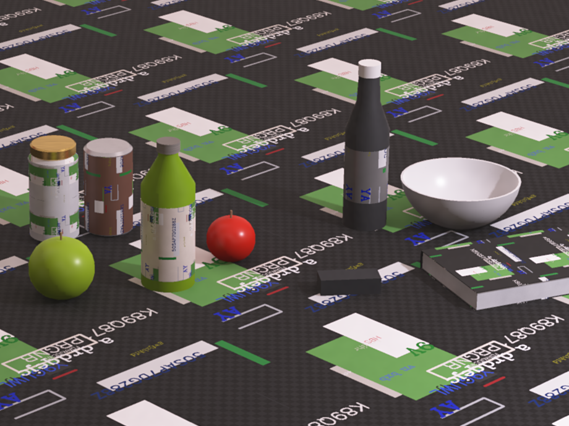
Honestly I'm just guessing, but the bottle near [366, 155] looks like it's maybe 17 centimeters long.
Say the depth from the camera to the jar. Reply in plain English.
The depth of the jar is 317 centimeters.
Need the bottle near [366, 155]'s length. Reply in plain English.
Along its longest axis, the bottle near [366, 155] measures 24 centimeters.
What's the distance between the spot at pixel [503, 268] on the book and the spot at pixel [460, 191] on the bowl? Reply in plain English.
In the real scene, the spot at pixel [503, 268] on the book and the spot at pixel [460, 191] on the bowl are separated by 29 centimeters, point to point.
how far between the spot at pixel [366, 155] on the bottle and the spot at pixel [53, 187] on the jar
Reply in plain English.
The straight-line distance between the spot at pixel [366, 155] on the bottle and the spot at pixel [53, 187] on the jar is 42 centimeters.
